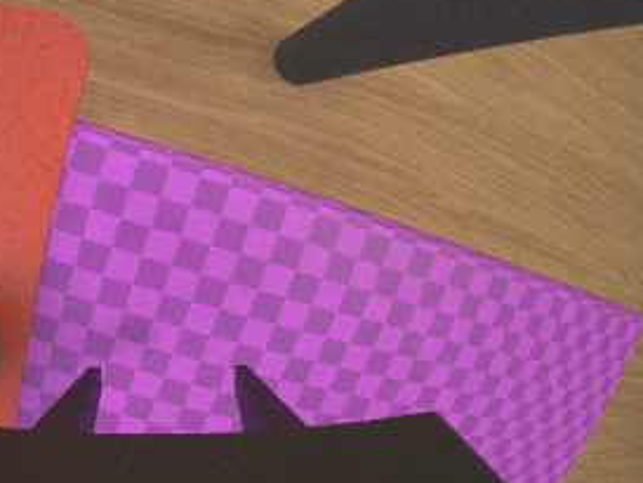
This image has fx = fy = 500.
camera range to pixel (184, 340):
17.4 cm
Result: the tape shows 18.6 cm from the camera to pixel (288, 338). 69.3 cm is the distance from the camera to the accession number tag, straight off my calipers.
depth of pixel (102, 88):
73.8 cm
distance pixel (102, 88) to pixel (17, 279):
69.5 cm
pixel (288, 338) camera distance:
18.6 cm
